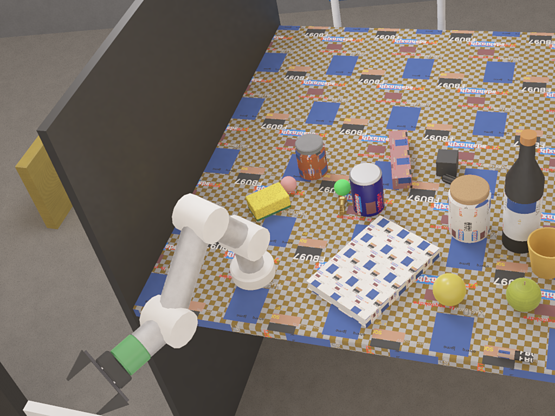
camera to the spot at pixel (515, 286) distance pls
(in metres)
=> 1.55 m.
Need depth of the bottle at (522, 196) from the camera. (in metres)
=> 1.57 m.
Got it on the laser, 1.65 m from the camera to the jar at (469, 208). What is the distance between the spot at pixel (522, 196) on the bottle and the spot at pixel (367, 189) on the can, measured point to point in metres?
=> 0.35 m.
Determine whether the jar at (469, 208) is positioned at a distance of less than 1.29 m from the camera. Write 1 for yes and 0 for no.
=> 0
